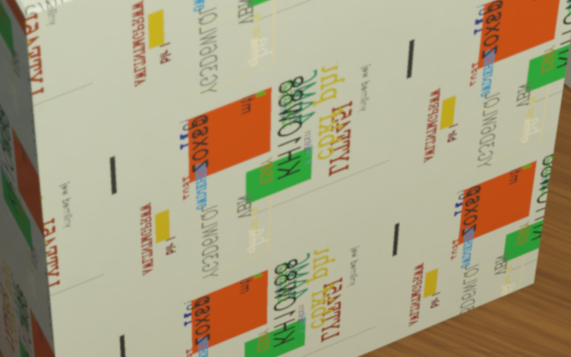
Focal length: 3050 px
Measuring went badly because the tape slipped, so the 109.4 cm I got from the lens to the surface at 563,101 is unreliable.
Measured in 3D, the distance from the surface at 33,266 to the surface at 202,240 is 4.2 cm.
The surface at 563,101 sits 89.4 cm from the camera.
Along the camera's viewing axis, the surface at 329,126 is 74.3 cm out.
